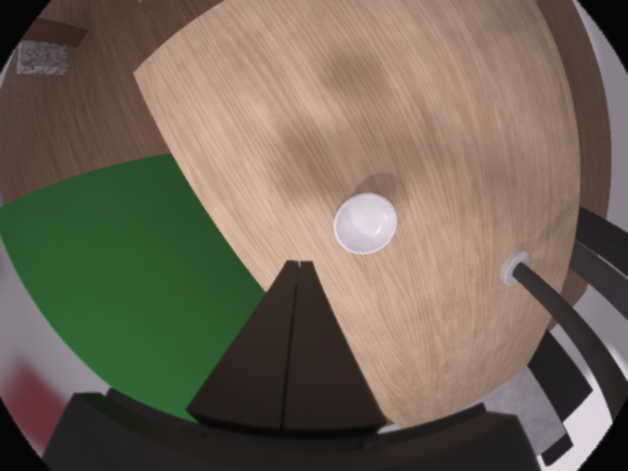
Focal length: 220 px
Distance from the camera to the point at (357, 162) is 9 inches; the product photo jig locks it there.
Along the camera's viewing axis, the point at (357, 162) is 9 inches out.
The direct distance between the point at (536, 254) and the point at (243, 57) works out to 24 inches.
